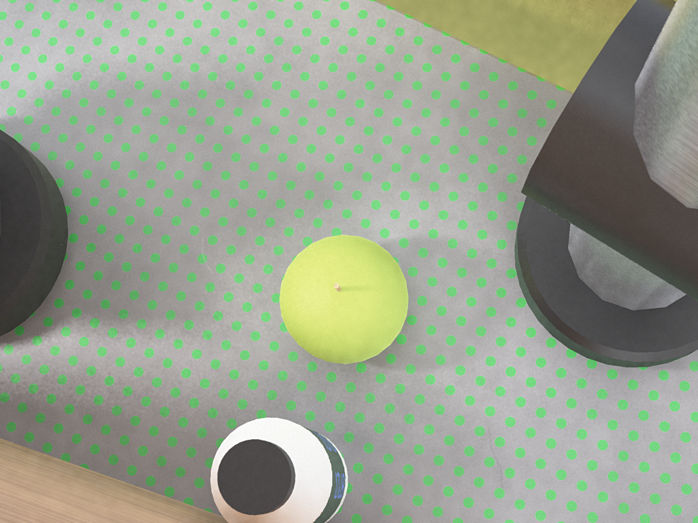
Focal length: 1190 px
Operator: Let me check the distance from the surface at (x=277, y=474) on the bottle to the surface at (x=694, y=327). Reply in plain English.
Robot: A string stretched from the surface at (x=277, y=474) on the bottle to the surface at (x=694, y=327) would measure 8.7 inches.
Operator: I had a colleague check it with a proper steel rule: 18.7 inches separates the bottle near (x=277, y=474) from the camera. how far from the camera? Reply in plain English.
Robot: The distance from the camera to the bottle near (x=277, y=474) is 18.7 inches.
